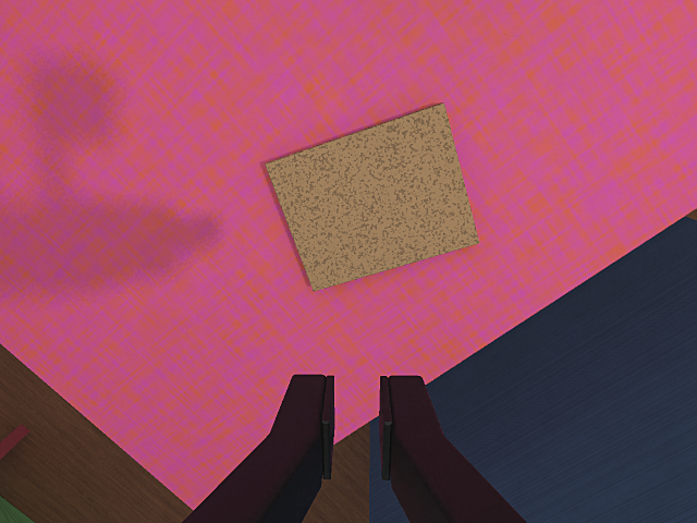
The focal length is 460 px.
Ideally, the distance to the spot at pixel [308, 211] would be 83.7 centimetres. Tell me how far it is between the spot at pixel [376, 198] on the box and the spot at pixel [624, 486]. 52 centimetres
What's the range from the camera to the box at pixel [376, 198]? 39.8 centimetres
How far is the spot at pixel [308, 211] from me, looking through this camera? 40.5 centimetres
